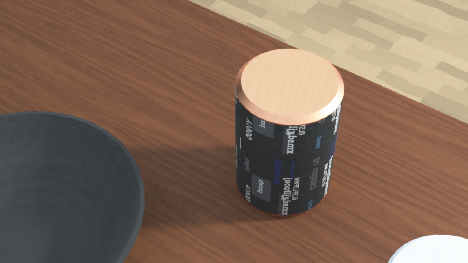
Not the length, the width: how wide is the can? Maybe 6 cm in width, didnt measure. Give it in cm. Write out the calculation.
Depth ~ 46.7 cm
Edges: (235, 132), (337, 132)
Span in the image = 337 - 235 = 102 px
Focal length ~ 670 px
Physical span = depth * span in the image / focal length = 46.7 * 102 / 670 = 7.1 cm
